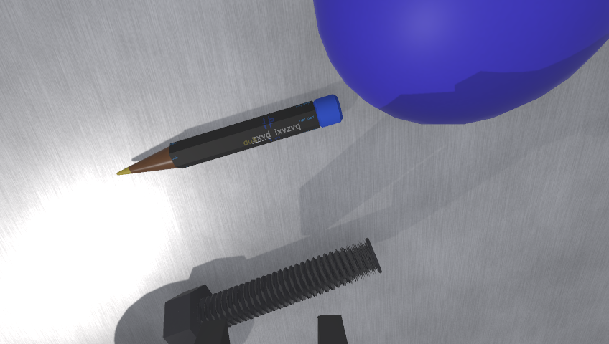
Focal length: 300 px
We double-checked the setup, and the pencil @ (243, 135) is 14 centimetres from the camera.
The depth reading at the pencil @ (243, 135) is 14 centimetres.
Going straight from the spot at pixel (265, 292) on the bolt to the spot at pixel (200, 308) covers 4 centimetres.
